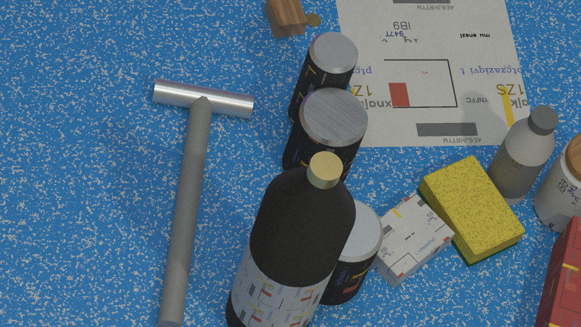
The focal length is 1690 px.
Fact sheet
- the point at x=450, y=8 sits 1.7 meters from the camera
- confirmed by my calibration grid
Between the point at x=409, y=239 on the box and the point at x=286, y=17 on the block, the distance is 0.26 meters.
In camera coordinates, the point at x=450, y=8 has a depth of 1.7 meters.
